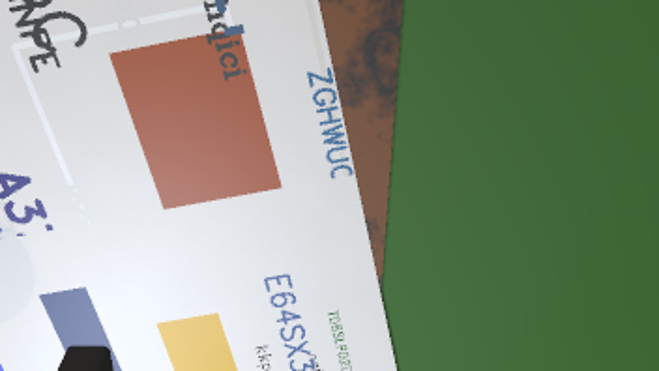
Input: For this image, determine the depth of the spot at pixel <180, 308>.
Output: 26.4 cm
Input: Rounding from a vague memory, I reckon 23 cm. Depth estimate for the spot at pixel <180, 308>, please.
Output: 26.4 cm
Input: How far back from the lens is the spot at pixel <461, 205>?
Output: 24.8 cm
